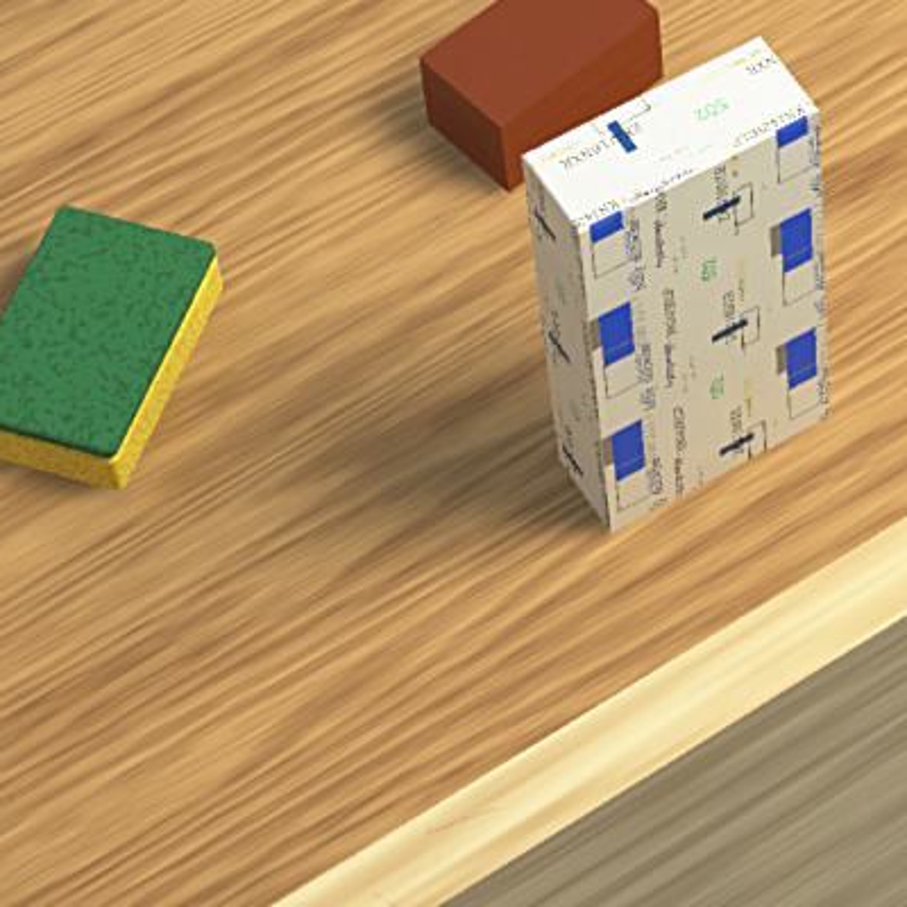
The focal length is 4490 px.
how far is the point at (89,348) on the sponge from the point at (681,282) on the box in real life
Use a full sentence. Taking depth into account, the point at (681,282) on the box and the point at (89,348) on the sponge are 24 centimetres apart.
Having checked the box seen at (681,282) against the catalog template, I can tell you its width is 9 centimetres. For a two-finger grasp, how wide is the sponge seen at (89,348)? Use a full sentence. The span of the sponge seen at (89,348) from edge to edge is 6 centimetres.
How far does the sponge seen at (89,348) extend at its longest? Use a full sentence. The overall length of the sponge seen at (89,348) works out to 9 centimetres.
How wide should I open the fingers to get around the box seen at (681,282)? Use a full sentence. The width across the box seen at (681,282) works out to 9 centimetres.
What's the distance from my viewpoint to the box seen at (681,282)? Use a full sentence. The box seen at (681,282) is at a depth of 136 centimetres.
